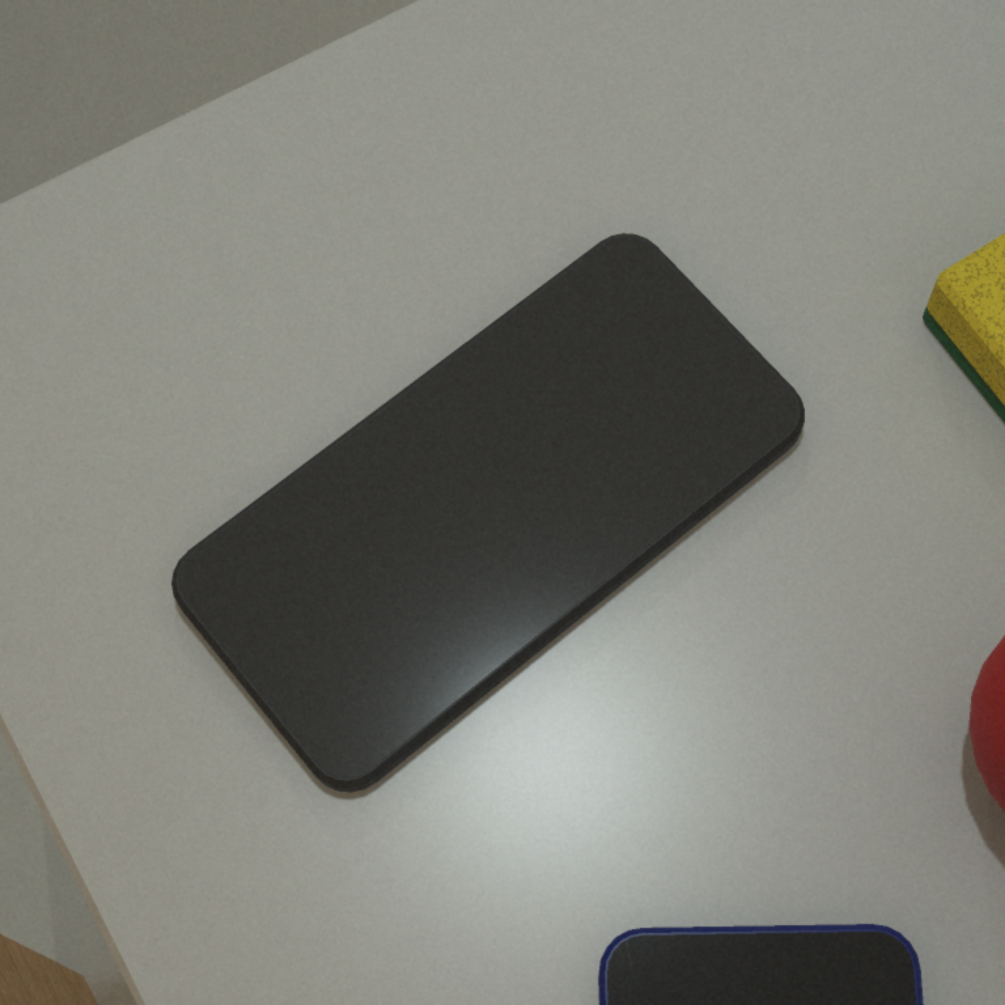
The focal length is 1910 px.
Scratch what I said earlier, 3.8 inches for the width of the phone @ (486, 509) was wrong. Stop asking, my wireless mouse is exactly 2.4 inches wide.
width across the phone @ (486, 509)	3 inches
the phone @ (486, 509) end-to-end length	6.2 inches
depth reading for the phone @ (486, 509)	19.2 inches
